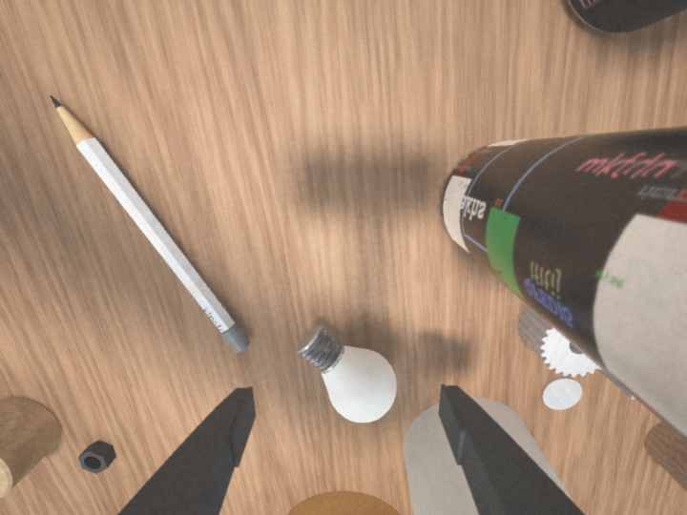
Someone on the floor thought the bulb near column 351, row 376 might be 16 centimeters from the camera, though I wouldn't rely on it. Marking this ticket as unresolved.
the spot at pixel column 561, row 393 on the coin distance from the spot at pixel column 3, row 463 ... 30 centimeters
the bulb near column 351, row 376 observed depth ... 15 centimeters
